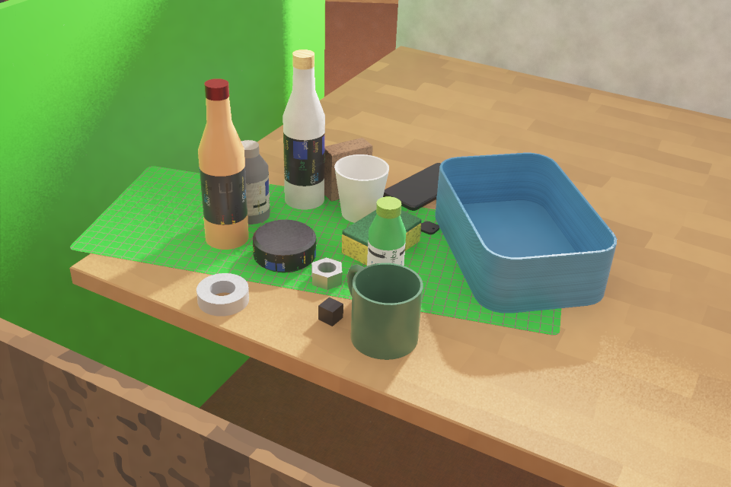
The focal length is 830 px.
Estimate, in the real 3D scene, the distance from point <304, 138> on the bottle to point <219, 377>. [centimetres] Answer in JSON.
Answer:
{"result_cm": 95.4}
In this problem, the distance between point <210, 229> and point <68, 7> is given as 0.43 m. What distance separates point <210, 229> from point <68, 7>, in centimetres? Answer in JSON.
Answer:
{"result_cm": 43}
